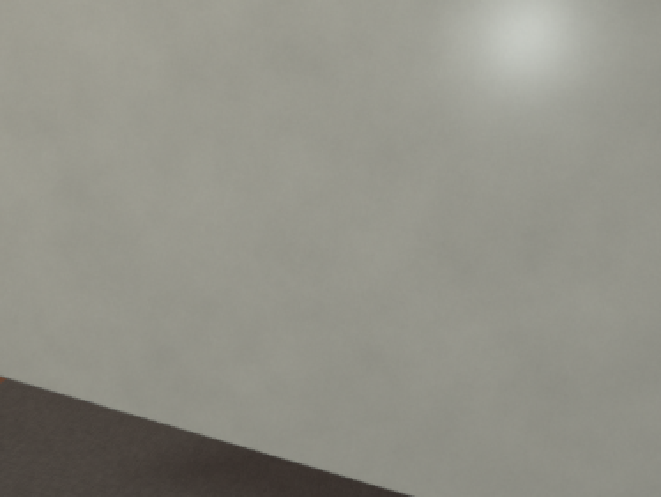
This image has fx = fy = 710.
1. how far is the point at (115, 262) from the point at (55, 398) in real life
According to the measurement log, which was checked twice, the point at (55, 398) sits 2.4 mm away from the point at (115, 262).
About 447 mm, going by the photo. Is 2.4 mm a typo?
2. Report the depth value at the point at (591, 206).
Roughly 332 mm.
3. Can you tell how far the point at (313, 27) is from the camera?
Approximately 336 mm.
